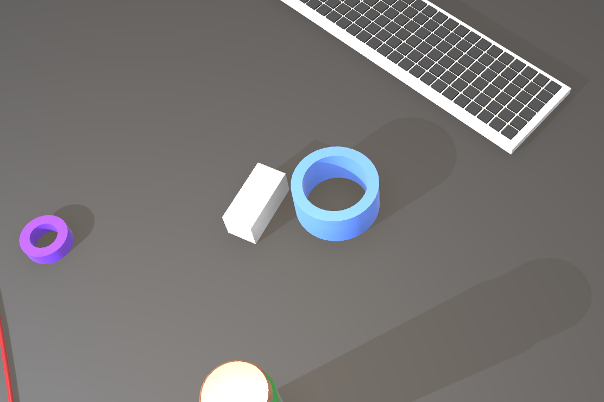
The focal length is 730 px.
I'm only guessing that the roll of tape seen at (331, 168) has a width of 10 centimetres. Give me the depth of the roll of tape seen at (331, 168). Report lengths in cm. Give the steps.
Real size ≈ 9.9 cm
Edge pixels: (292, 195), (379, 192)
Size in pixels = sqrt((379 - 292)^2 + (195 - 192)^2) = 87 px
Distance = focal length * real size / size in pixels = 730 * 9.9 / 87 = 83.1 cm
